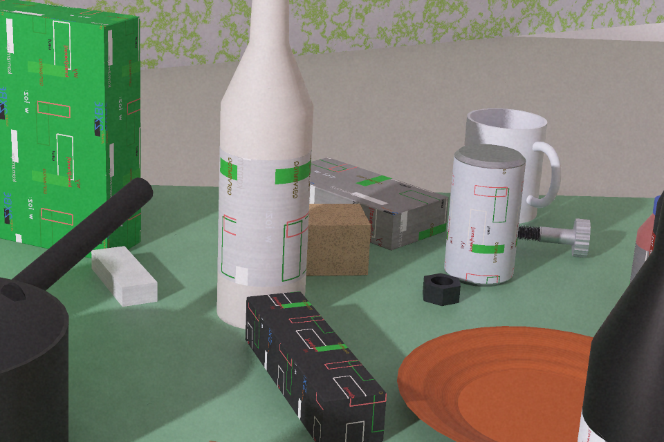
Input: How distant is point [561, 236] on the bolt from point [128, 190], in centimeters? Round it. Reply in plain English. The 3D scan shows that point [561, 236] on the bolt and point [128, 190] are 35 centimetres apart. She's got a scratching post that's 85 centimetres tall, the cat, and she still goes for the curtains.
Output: I get 35 centimetres.
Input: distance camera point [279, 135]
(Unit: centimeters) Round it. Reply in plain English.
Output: 72 centimetres.
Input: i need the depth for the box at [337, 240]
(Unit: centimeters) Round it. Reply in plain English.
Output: The depth is 84 centimetres.
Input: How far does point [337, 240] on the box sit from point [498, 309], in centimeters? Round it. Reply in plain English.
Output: I get 12 centimetres.
